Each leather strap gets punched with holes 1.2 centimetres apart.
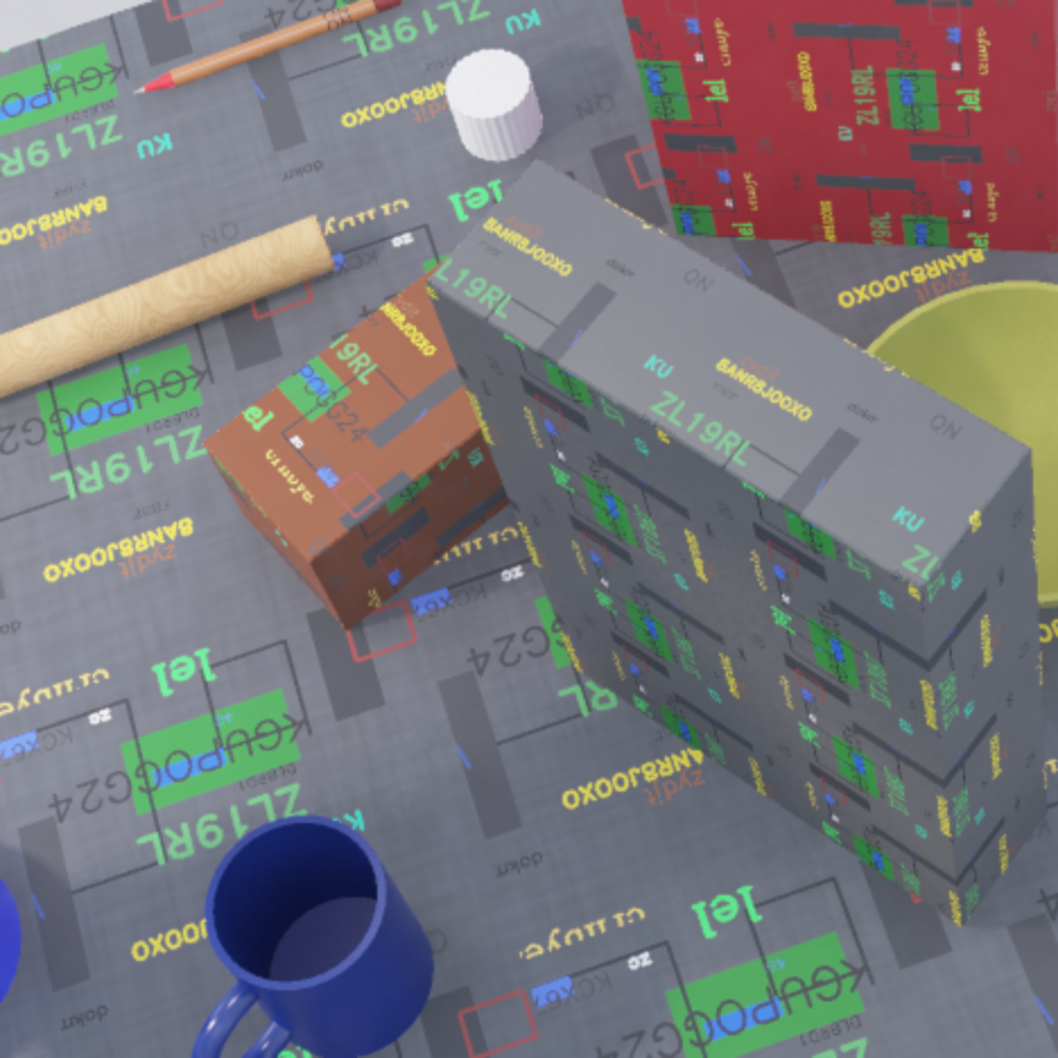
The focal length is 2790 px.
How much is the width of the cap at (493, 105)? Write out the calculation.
Depth ≈ 120.1 cm
Edges: (454, 118), (531, 92)
Size in pixels = sqrt((531 - 454)^2 + (118 - 92)^2) = 81 px
True size = depth * size in pixels / focal length = 120.1 * 81 / 2790 = 3.5 cm
